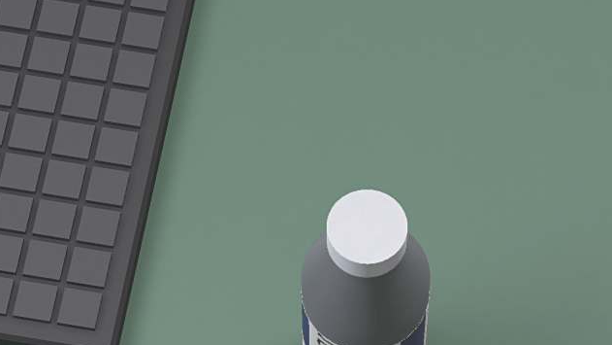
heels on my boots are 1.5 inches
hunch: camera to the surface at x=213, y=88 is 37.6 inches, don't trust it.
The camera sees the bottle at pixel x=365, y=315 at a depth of 43 inches.
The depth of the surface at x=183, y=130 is 49.5 inches.
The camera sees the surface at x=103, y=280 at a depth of 47.6 inches.
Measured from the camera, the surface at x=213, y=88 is 49.8 inches away.
